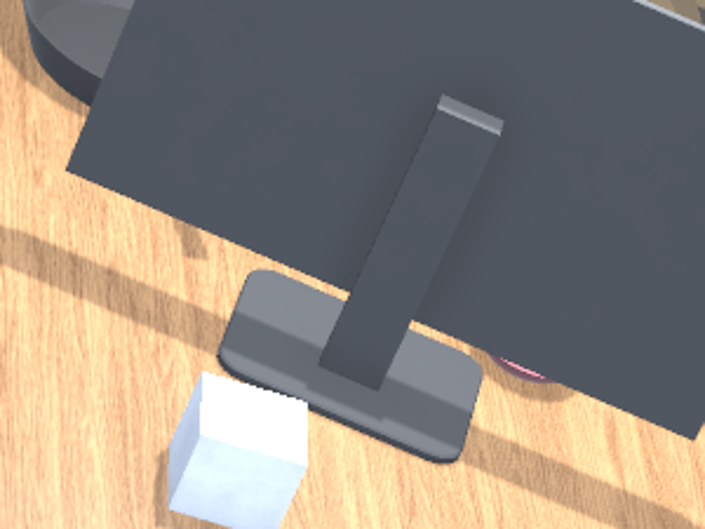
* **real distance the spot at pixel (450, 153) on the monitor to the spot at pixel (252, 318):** 0.8ft
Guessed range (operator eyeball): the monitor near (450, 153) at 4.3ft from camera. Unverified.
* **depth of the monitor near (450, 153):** 11.7ft
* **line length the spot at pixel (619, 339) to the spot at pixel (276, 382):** 0.9ft
